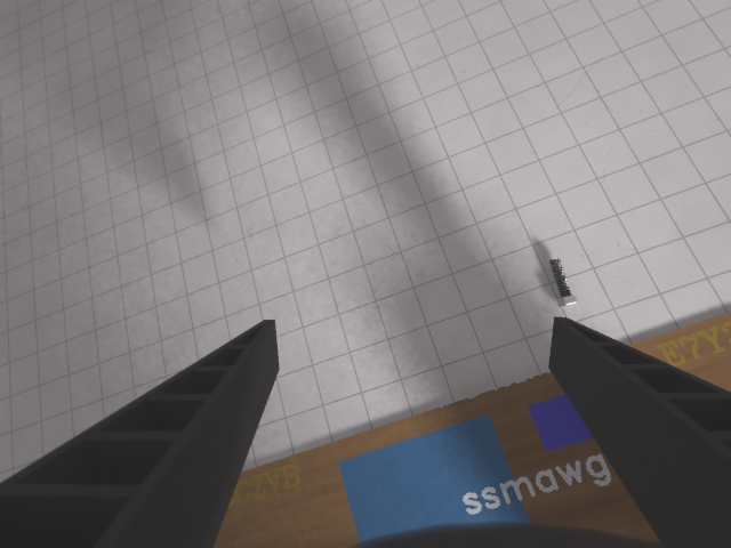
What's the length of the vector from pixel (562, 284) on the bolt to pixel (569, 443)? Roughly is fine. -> 5 centimeters
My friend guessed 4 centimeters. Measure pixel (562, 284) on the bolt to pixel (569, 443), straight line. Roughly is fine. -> 5 centimeters
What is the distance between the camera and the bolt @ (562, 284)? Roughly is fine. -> 16 centimeters
